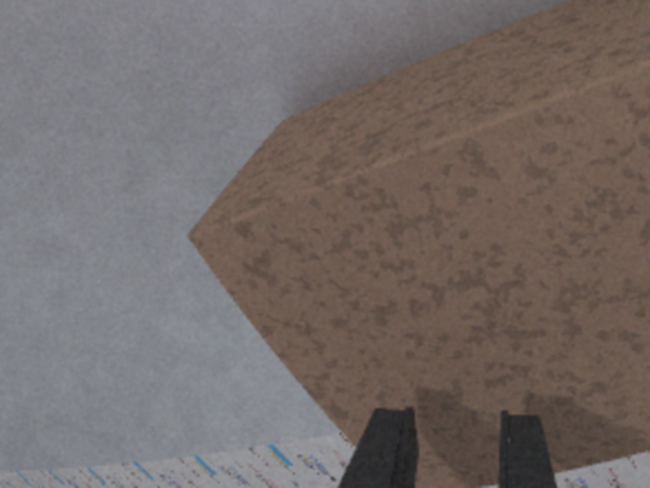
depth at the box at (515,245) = 11.8 cm
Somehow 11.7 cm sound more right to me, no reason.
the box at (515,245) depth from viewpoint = 11.8 cm
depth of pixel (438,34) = 16.2 cm
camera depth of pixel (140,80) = 20.1 cm
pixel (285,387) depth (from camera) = 26.7 cm
